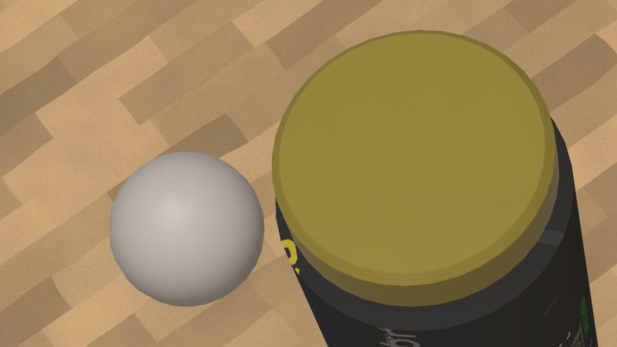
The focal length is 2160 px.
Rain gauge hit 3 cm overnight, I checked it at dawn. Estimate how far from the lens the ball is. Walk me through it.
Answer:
True size ≈ 4.2 cm
Edges: (121, 270), (252, 187)
Size in pixels = √((252 − 121)² + (270 − 187)²) = 155 px
Distance from the camera = focal length × true size / size in pixels = 2160 × 4.2 / 155 = 58.5 cm
